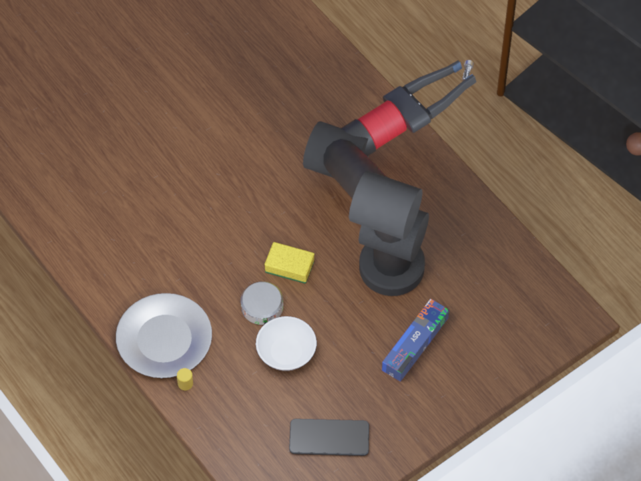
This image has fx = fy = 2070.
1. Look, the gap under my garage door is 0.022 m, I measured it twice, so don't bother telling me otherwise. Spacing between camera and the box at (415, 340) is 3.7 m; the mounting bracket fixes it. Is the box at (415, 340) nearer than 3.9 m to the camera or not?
Yes
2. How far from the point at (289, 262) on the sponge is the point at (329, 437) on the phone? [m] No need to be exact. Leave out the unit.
0.3
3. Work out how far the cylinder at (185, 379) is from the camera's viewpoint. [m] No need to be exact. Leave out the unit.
3.7
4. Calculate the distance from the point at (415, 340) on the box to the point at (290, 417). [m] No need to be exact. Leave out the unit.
0.3
